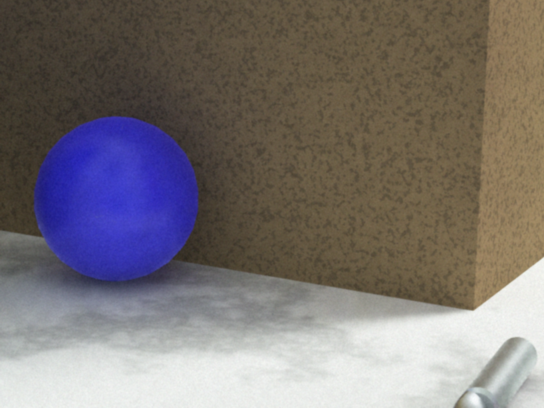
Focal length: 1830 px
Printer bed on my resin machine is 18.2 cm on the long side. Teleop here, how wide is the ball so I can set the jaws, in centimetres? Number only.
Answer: 4.2
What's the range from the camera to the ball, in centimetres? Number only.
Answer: 46
